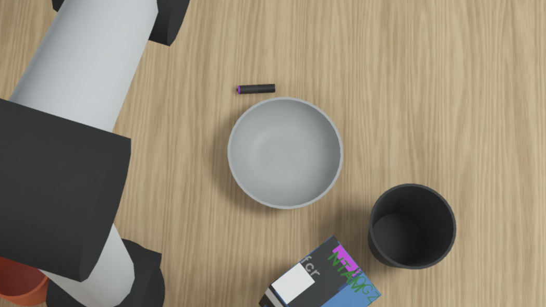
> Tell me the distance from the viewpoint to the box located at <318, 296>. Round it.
86 centimetres.
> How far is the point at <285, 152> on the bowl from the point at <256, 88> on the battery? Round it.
8 centimetres.
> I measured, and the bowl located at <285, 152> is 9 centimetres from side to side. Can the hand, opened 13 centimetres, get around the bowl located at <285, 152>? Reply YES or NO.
YES.
